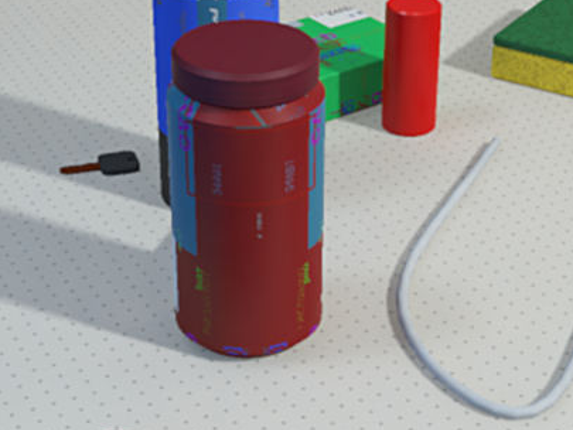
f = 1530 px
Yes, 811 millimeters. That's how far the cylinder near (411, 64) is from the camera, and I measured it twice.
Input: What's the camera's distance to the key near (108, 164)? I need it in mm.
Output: The depth is 797 millimeters.
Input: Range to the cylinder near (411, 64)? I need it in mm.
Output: The camera is 811 millimeters from the cylinder near (411, 64).
